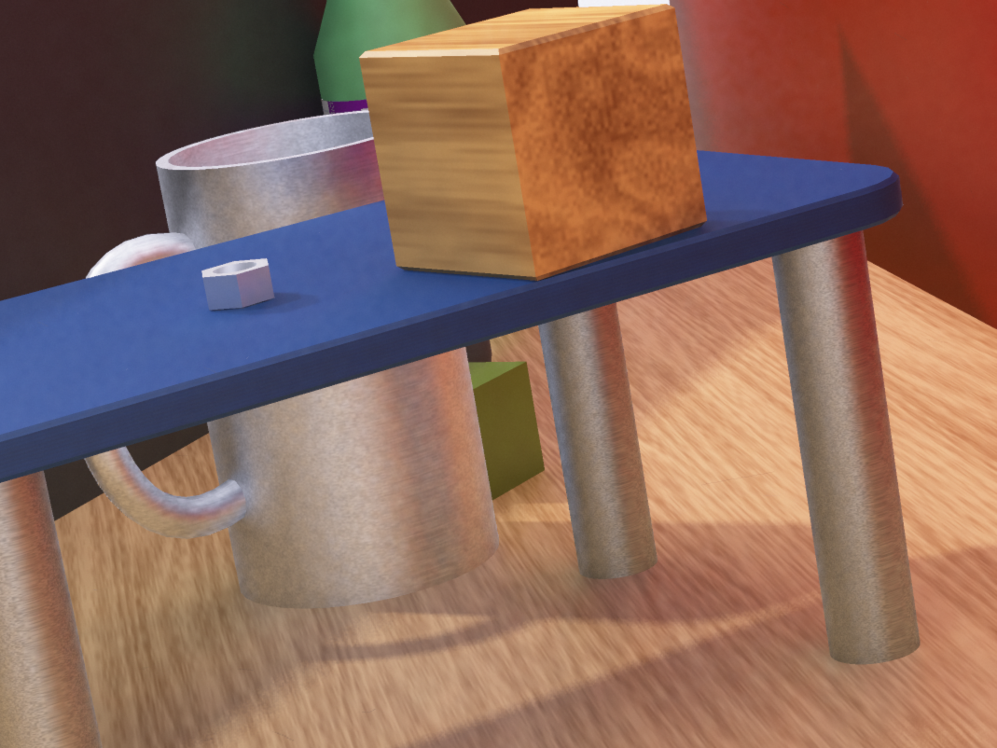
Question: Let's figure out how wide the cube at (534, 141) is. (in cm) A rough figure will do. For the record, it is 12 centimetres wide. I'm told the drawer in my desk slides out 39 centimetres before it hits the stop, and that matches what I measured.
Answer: 12

